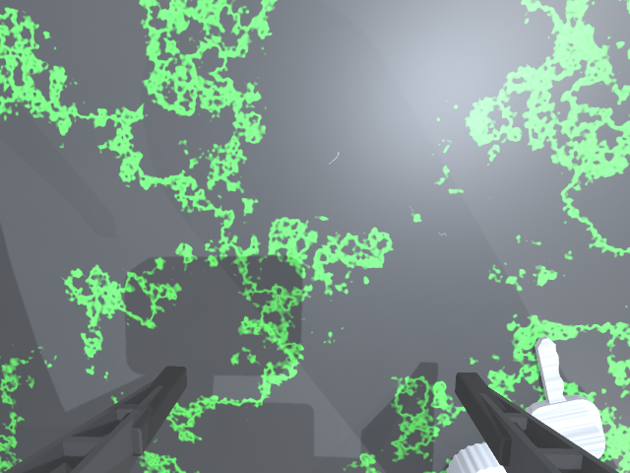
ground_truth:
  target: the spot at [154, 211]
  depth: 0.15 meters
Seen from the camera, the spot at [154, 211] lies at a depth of 0.15 meters.
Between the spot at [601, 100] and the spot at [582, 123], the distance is 0.01 meters.
